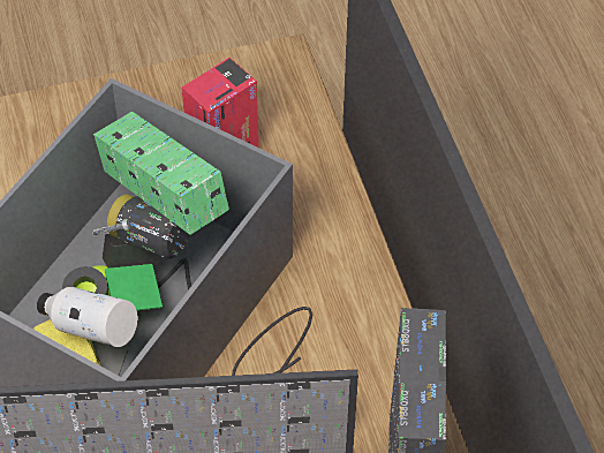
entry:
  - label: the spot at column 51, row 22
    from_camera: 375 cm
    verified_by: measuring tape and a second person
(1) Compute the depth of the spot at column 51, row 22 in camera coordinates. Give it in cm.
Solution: 375 centimetres
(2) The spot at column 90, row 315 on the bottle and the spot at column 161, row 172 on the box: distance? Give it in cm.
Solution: approx. 21 centimetres
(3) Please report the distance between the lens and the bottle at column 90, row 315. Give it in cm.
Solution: approx. 197 centimetres
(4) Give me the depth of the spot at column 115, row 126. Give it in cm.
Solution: approx. 210 centimetres
